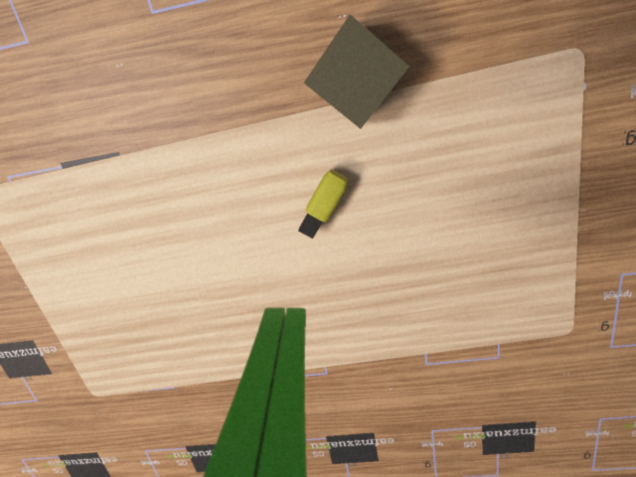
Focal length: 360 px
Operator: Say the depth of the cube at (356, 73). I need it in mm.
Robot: around 196 mm
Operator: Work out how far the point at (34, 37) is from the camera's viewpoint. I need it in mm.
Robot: around 239 mm
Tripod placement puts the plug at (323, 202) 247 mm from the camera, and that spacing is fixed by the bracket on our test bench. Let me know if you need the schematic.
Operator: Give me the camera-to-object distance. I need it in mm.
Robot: 247 mm
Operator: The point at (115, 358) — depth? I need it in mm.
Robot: around 338 mm
